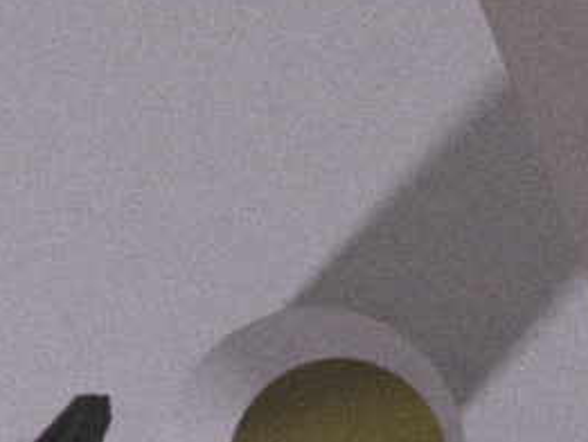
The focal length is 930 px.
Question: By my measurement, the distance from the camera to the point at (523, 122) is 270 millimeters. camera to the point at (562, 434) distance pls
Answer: 251 millimeters.

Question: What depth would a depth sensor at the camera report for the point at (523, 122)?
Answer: 270 millimeters.

